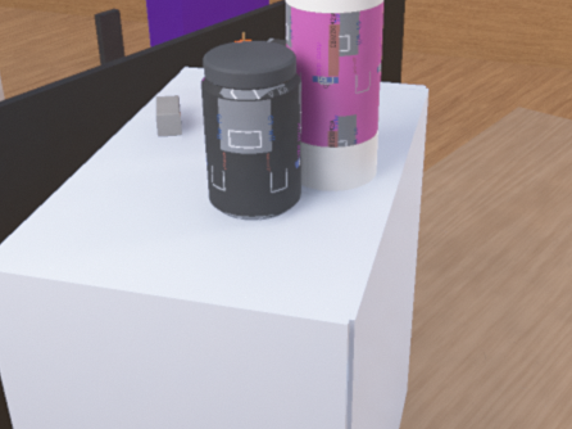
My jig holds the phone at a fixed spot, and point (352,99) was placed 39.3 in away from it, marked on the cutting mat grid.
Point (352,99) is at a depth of 39.3 in.
